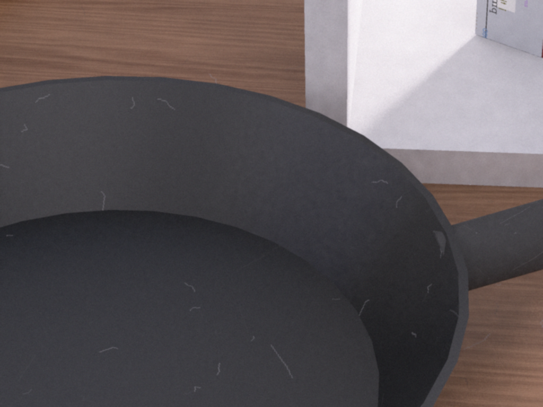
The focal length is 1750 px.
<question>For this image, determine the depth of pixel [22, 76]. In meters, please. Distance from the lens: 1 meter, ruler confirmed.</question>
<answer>1 meter</answer>
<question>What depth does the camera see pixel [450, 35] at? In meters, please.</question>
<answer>0.985 meters</answer>
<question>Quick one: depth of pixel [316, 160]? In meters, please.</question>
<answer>0.846 meters</answer>
